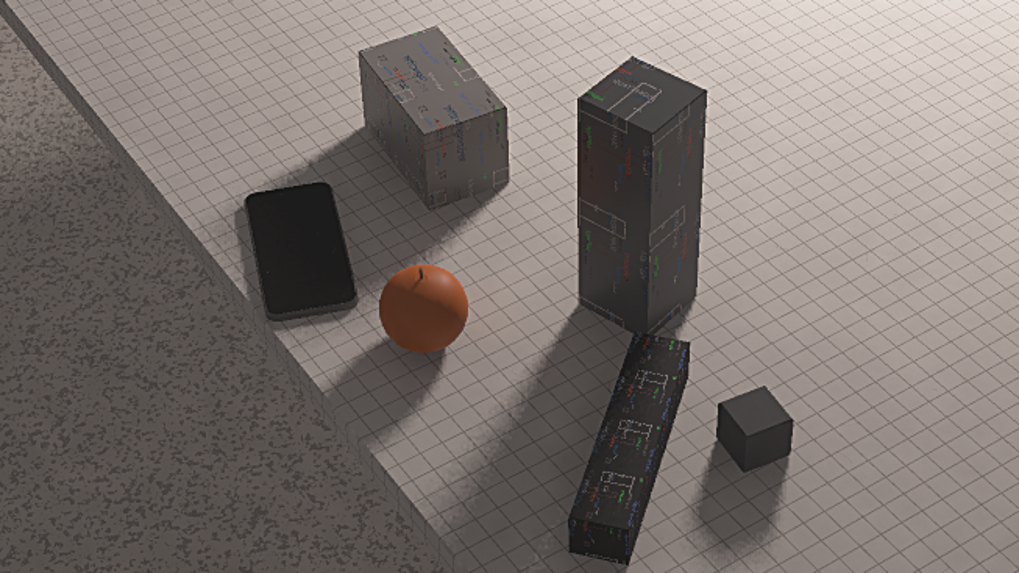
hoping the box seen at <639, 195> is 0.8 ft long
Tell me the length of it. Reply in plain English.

0.7 ft or so.

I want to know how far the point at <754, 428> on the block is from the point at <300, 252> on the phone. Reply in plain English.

It's about 1.4 ft.

